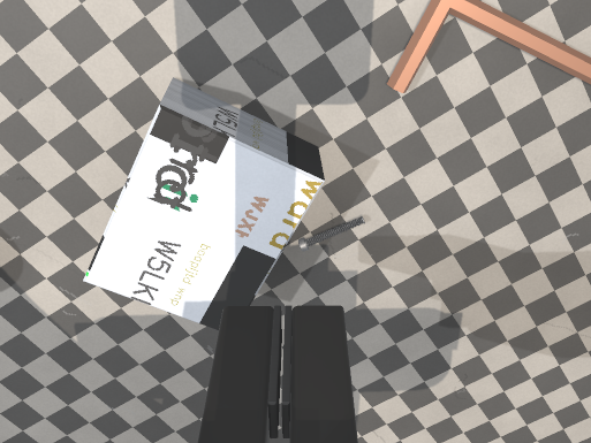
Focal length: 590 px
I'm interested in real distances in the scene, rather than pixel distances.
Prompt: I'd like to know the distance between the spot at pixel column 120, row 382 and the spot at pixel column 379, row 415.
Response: Estimated: 11cm.

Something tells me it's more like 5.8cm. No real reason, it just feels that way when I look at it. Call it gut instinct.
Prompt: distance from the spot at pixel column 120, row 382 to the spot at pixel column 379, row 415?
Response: I get 11cm.

